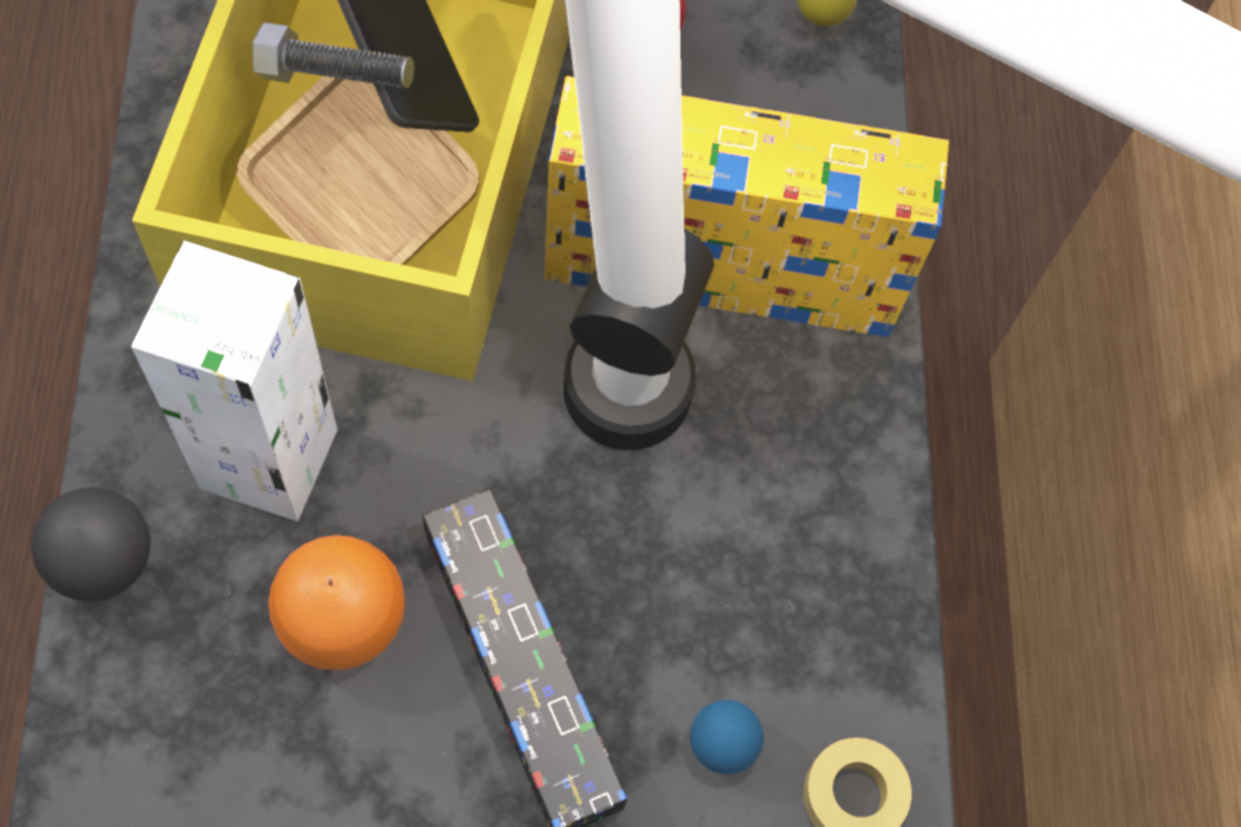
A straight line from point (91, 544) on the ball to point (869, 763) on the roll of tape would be 46.3 cm long.
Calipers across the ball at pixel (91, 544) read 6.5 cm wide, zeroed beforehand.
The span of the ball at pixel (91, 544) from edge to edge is 6.5 cm.
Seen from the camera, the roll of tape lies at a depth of 97.2 cm.
